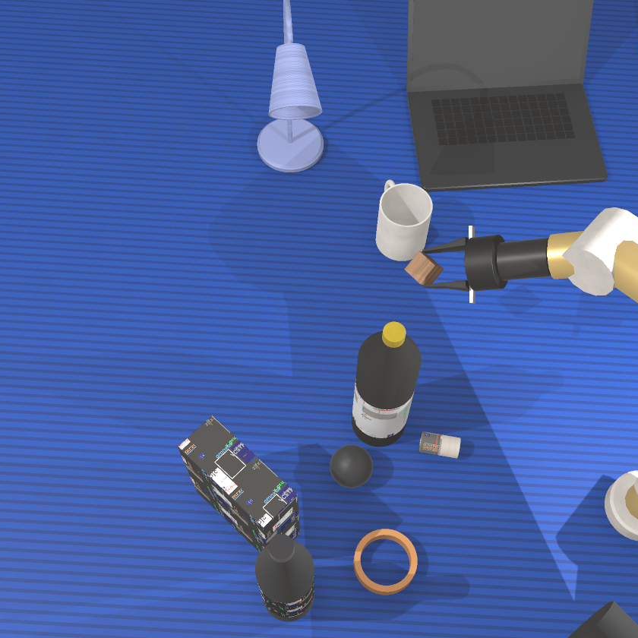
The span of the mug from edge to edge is 8.6 cm.
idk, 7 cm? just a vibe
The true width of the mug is 8.6 cm.
